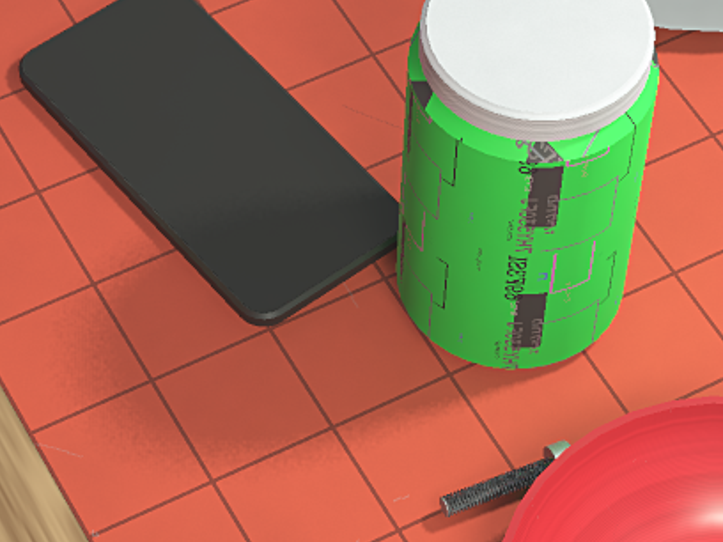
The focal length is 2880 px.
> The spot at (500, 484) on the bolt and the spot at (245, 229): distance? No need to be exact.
15 cm
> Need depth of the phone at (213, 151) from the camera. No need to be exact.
110 cm
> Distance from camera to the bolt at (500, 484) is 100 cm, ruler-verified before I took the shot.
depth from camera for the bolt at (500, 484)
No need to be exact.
100 cm
